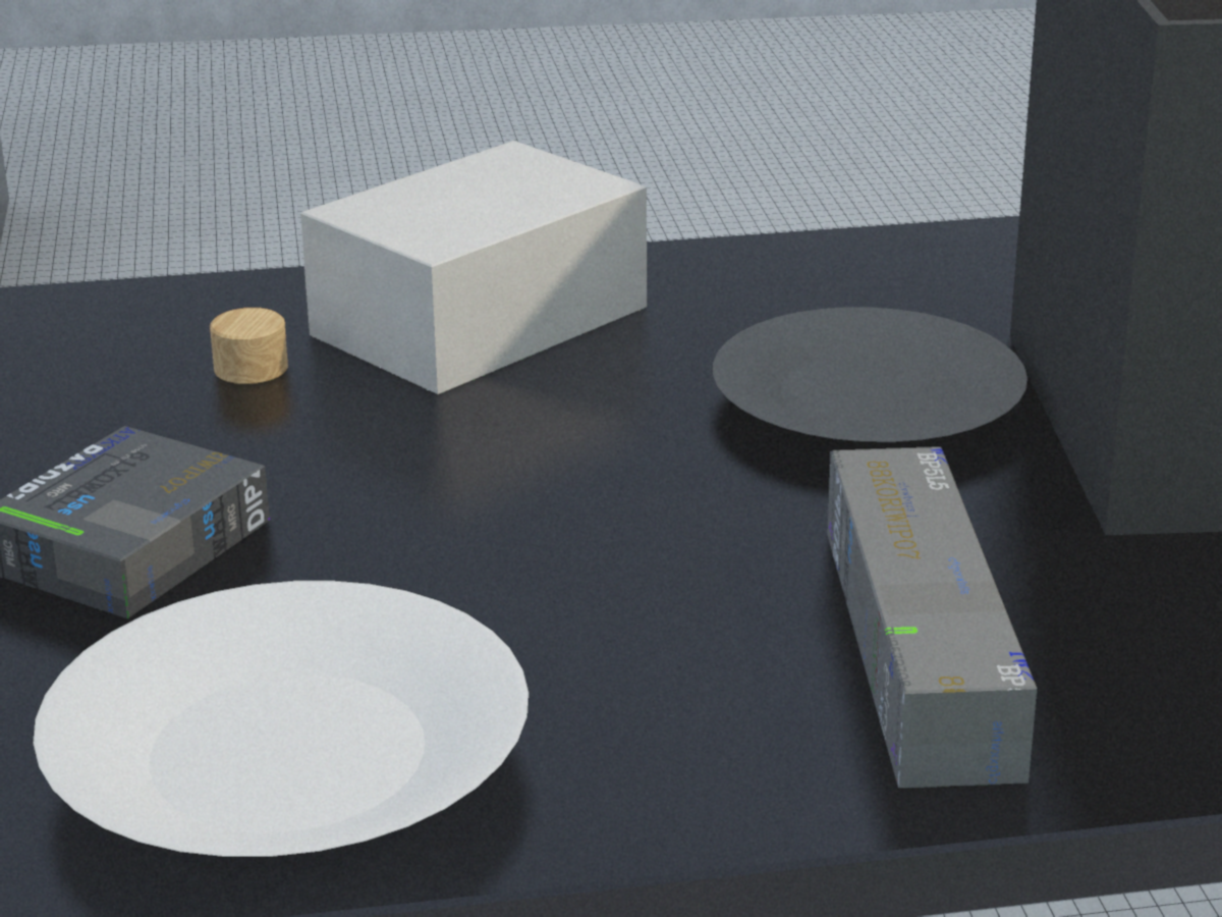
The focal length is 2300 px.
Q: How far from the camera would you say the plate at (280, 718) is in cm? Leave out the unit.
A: 84.4
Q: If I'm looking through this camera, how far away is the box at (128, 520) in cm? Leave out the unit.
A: 92.9
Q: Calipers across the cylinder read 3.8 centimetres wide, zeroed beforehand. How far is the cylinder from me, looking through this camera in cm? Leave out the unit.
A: 119.6
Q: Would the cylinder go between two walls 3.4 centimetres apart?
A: Nope.
